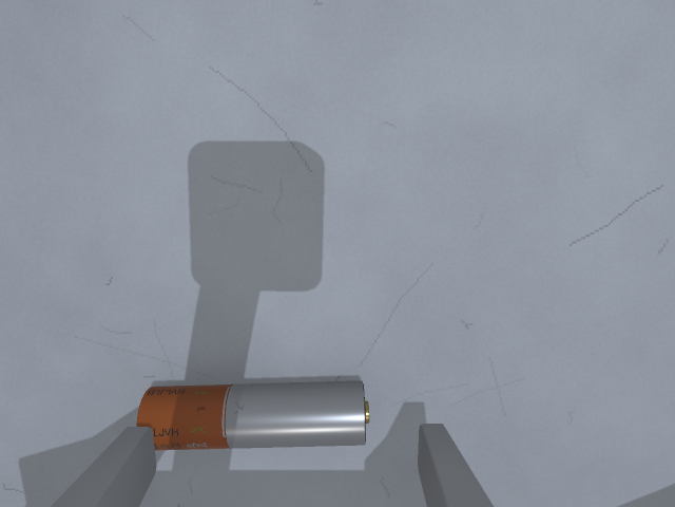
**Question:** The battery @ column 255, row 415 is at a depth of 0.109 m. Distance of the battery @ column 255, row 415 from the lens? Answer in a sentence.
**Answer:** The battery @ column 255, row 415 is at a depth of 0.109 m.

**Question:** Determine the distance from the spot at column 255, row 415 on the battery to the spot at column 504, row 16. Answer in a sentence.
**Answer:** The segment joining the spot at column 255, row 415 on the battery and the spot at column 504, row 16 has a length of 0.106 m.

